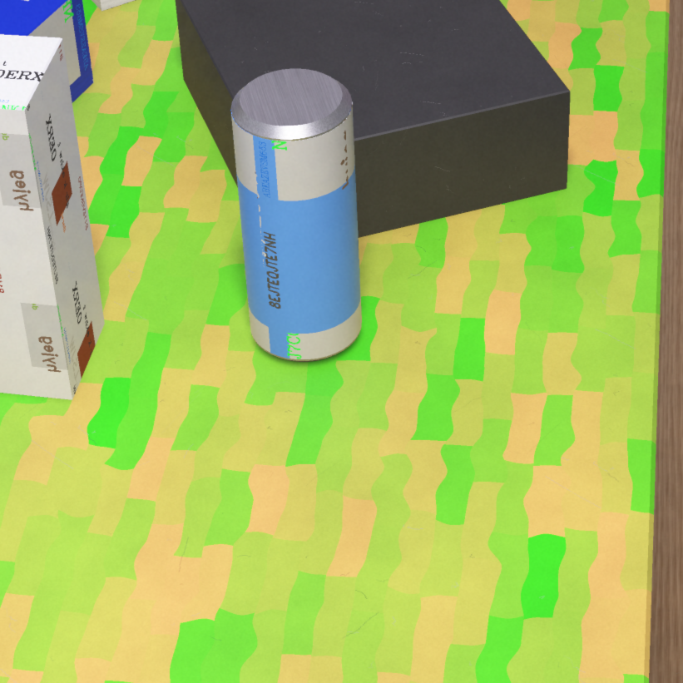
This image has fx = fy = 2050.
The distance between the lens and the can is 0.9 meters.
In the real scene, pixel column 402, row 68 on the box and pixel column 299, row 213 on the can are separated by 0.17 meters, point to point.
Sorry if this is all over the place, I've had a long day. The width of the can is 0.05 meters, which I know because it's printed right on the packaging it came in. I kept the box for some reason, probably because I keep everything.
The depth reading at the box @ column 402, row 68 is 1 meter.
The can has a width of 0.05 meters.
